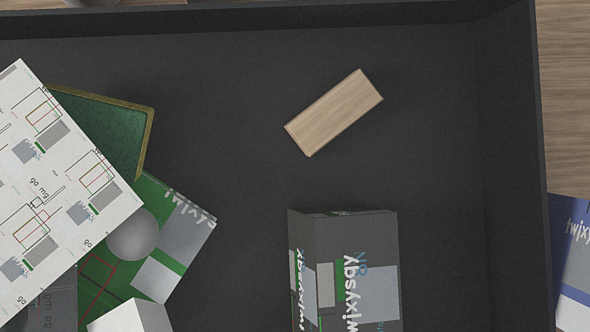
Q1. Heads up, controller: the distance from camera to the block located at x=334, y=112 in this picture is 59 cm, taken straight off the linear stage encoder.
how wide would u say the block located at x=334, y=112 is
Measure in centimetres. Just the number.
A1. 3.4

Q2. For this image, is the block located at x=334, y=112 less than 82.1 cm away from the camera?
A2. yes

